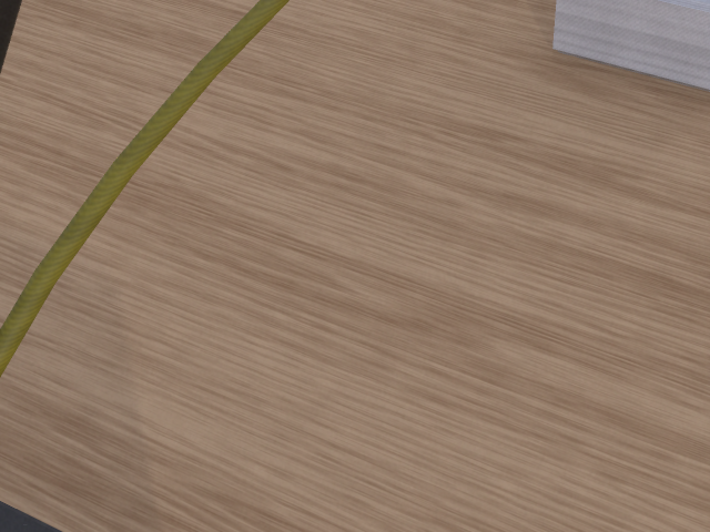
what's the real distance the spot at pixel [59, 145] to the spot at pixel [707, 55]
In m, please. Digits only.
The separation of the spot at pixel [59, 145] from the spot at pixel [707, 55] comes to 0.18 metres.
0.18

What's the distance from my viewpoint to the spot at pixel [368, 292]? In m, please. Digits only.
0.335

